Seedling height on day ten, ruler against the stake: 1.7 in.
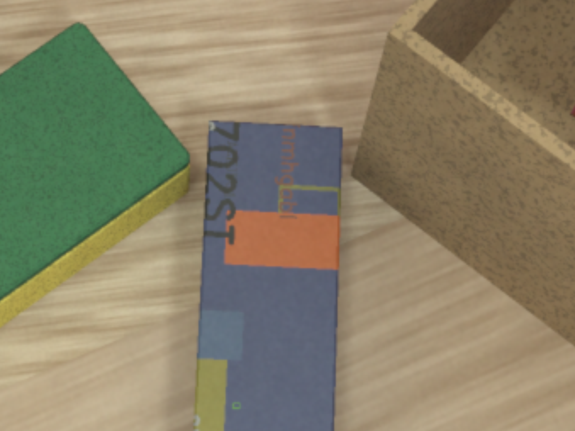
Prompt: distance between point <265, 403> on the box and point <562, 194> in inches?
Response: 4.5

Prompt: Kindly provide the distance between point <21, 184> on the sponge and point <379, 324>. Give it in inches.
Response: 5.1

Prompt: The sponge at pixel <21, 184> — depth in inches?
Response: 24

